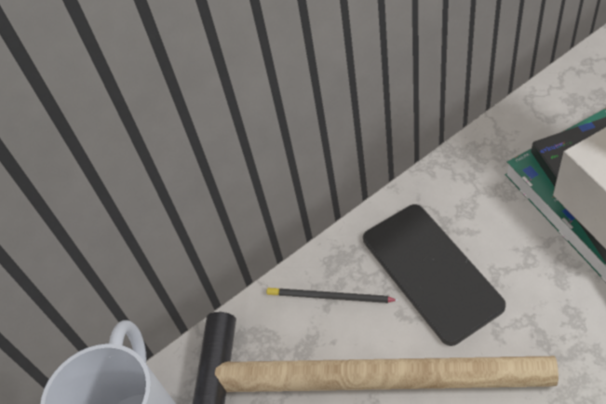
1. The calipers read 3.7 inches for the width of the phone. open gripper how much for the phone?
3.7 inches
